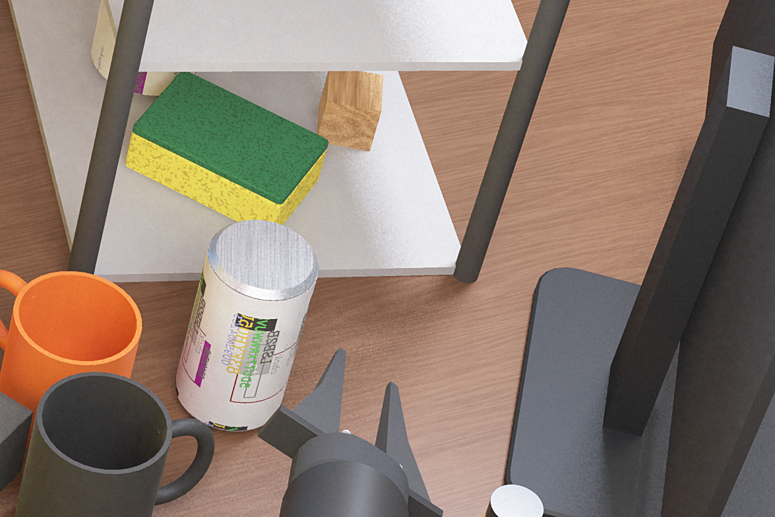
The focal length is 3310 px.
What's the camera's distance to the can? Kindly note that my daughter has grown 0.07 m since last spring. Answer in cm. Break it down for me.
Real size ≈ 13.3 cm
Edge pixels: (215, 428), (274, 222)
Apparent size = √((274 - 215)² + (428 - 222)²) = 214 px
Depth = focal length · real size / apparent size = 3310 · 13.3 / 214 = 205.7 cm
